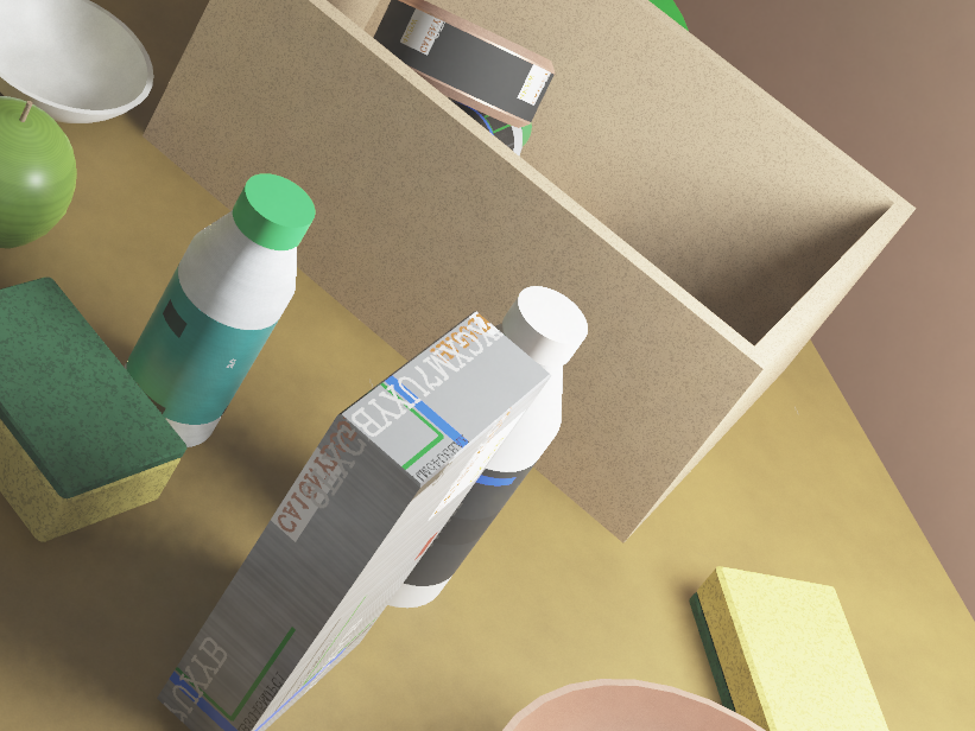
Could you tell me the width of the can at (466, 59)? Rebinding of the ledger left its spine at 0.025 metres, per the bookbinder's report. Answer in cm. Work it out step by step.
Distance ≈ 100.8 cm
Endpoints: (445, 94), (477, 26)
Size in pixels = √((477 - 445)² + (94 - 26)²) = 75 px
Focal length ≈ 2210 px
Physical size = distance · size in pixels / focal length = 100.8 · 75 / 2210 = 3.4 cm
